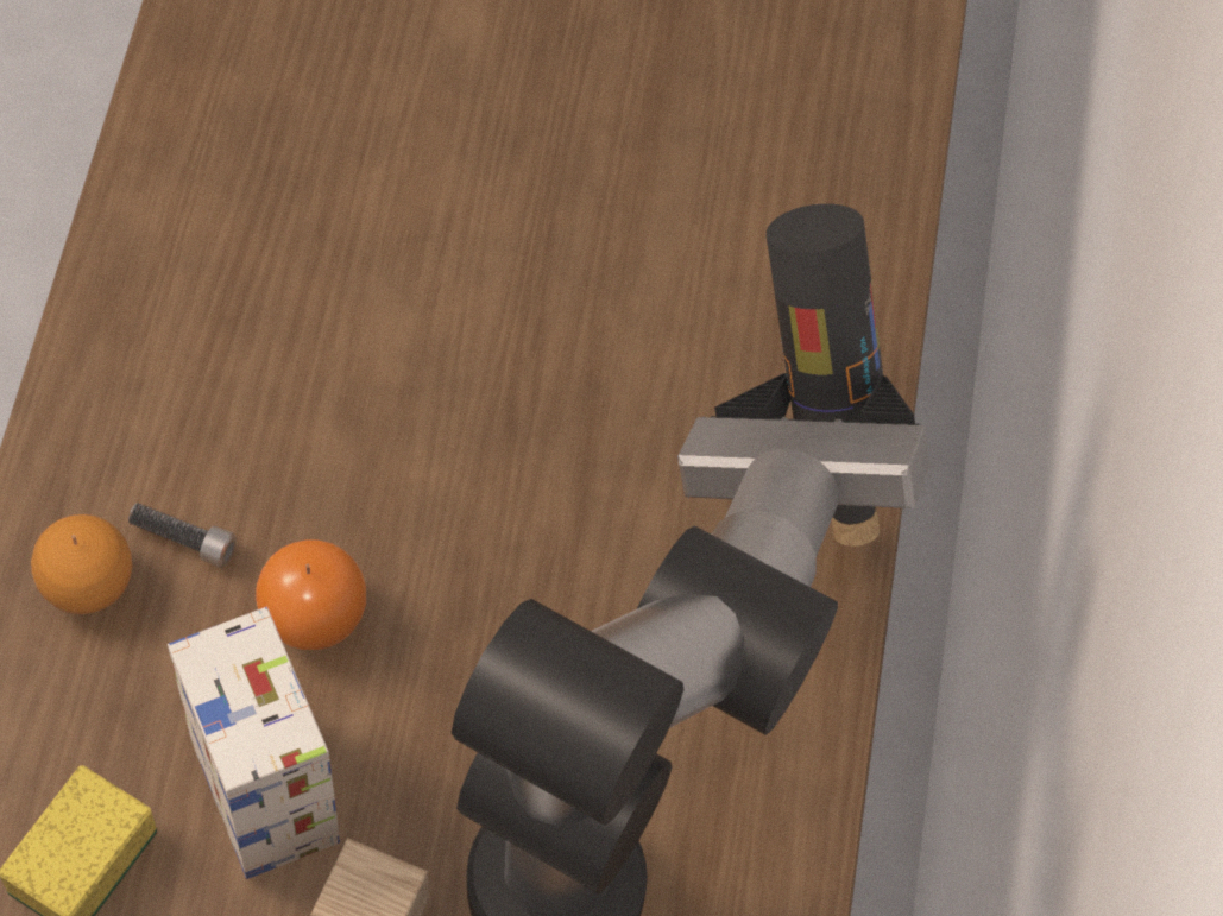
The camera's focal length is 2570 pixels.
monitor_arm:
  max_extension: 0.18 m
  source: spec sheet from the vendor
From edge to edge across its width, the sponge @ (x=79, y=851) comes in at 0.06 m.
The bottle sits 1.5 m from the camera.
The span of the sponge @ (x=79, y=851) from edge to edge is 0.06 m.
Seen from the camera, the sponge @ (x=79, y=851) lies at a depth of 1.5 m.
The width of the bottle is 0.06 m.
